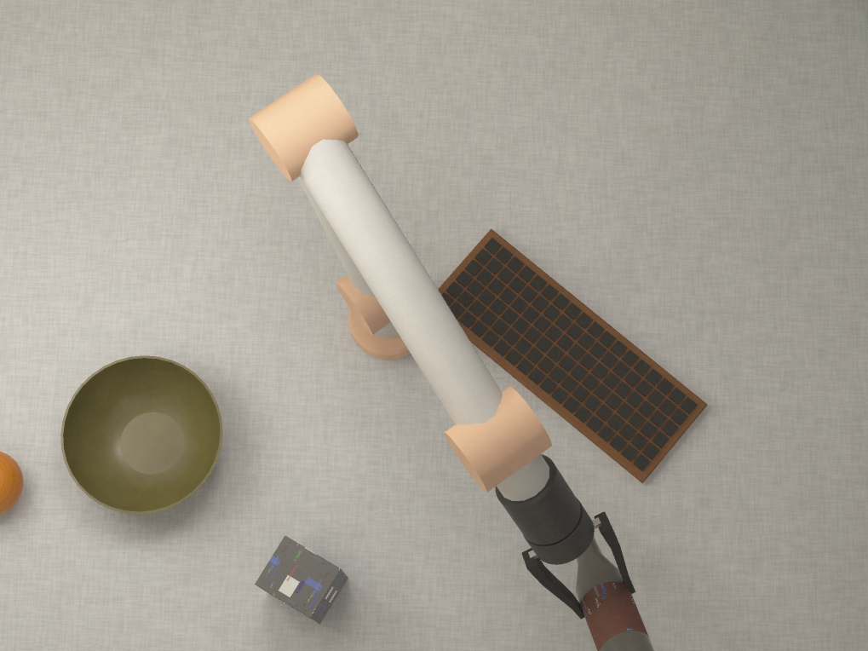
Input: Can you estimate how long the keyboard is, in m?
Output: 0.36
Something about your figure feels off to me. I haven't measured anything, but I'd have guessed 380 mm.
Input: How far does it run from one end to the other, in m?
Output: 0.36
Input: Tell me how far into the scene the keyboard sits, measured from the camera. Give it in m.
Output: 2.04
